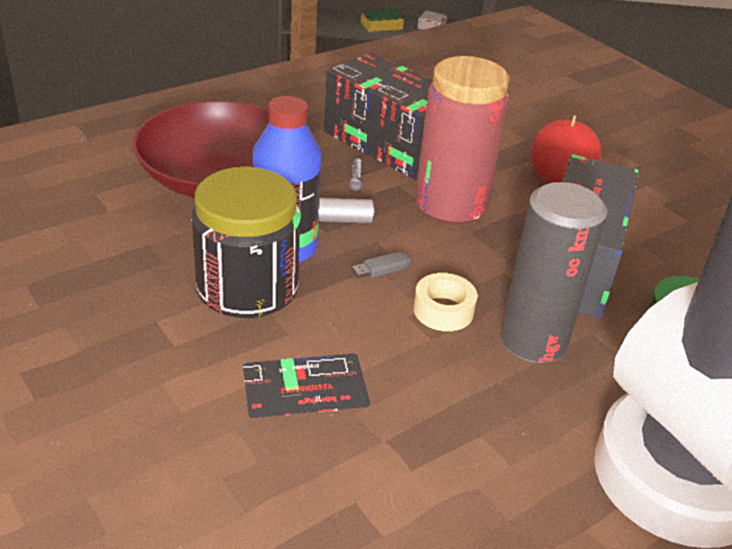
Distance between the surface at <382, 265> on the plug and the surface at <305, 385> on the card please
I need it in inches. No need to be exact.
6 inches.
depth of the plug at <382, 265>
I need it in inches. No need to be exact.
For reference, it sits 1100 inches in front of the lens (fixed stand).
Roughly 29 inches. The 1100 inches figure must have the wrong number or unit.
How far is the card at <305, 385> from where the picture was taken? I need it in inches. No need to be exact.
25 inches.
